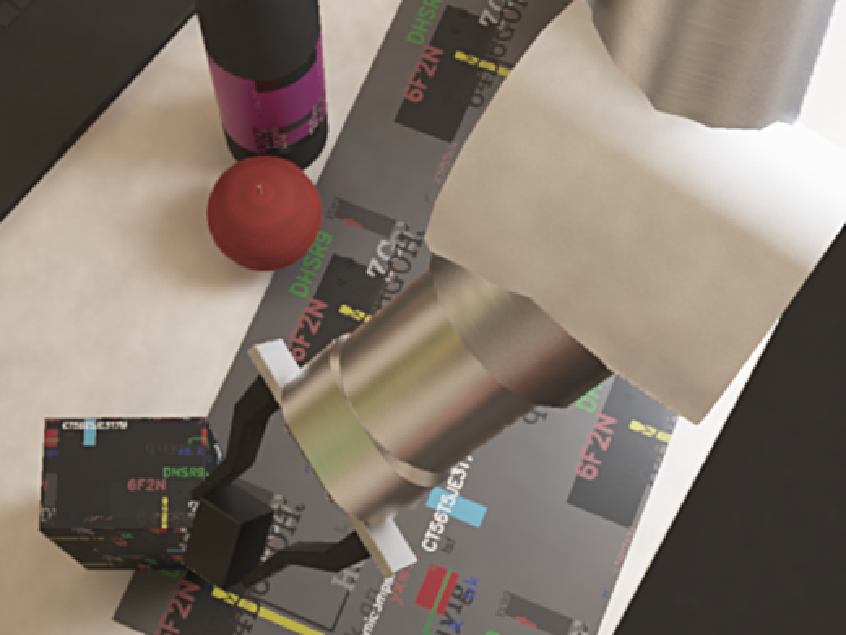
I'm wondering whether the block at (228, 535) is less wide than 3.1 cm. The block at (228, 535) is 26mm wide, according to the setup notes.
yes

